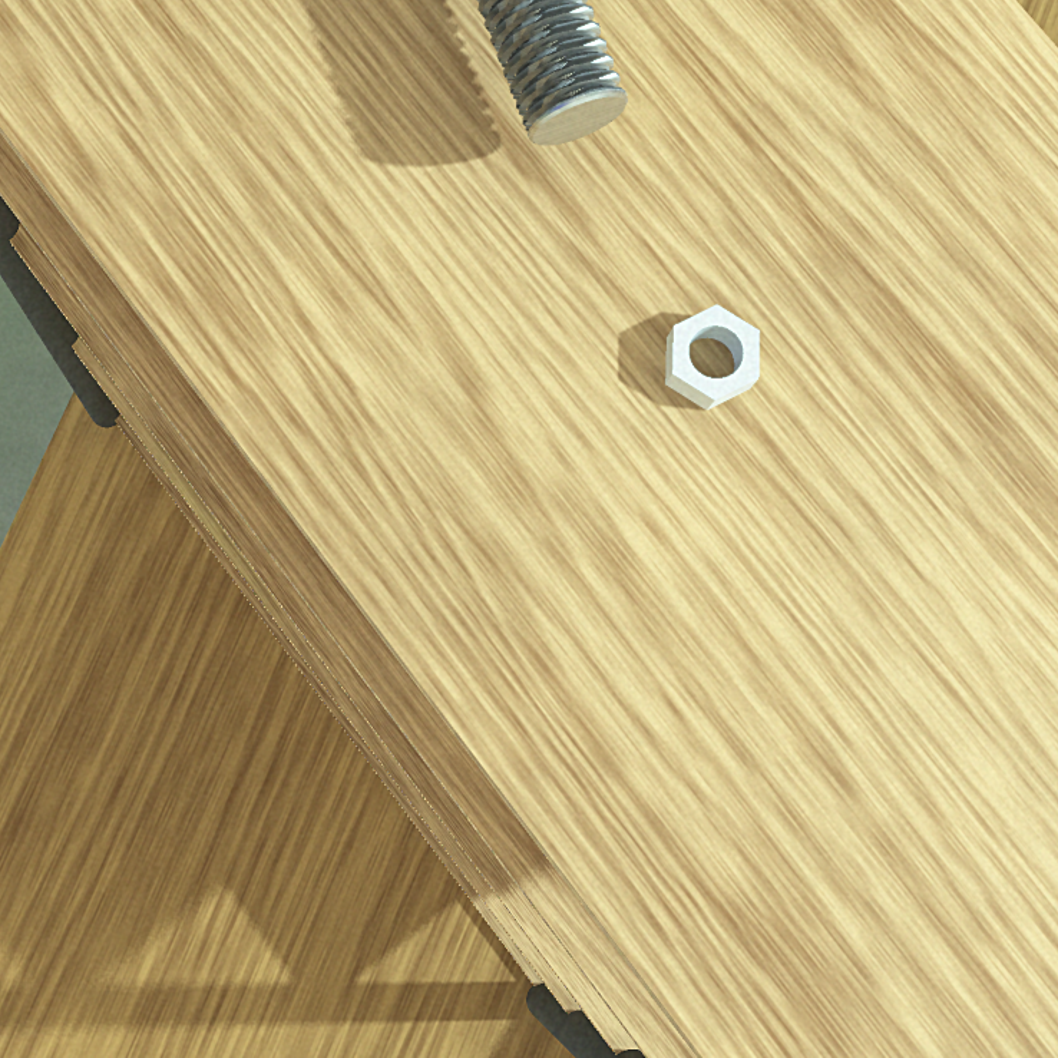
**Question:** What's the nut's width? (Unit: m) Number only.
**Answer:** 0.018

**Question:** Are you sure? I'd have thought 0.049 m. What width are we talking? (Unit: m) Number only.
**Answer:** 0.018

